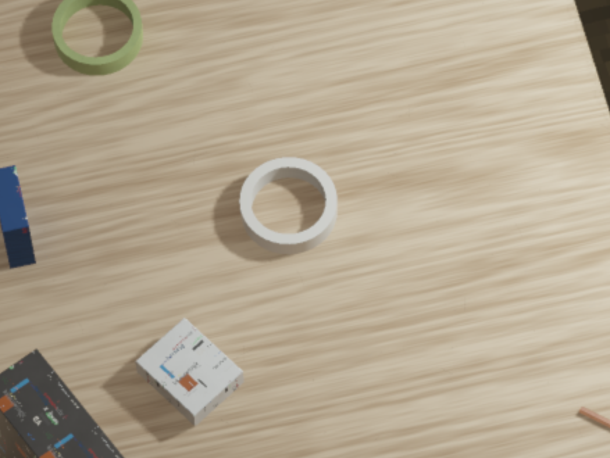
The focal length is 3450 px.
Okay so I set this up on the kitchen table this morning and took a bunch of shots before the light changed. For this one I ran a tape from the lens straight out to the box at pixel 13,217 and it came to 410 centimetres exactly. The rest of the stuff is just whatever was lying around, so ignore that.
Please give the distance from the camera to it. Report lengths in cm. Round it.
410
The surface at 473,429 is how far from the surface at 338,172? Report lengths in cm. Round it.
38
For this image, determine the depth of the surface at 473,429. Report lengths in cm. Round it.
408
